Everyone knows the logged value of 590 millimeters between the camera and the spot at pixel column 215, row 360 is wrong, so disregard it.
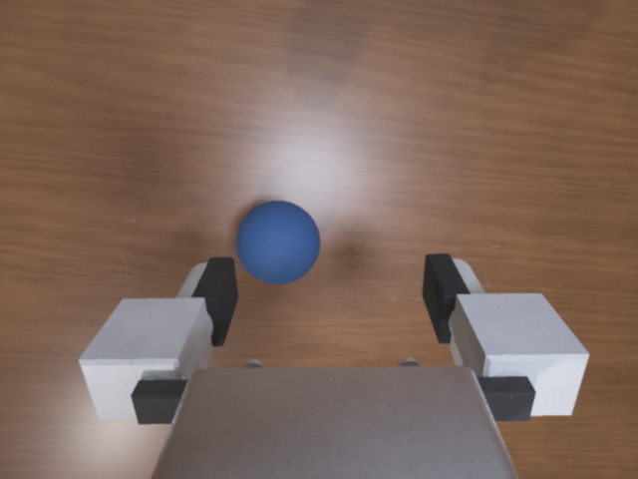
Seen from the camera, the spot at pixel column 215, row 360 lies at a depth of 258 millimeters.
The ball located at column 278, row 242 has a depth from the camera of 209 millimeters.
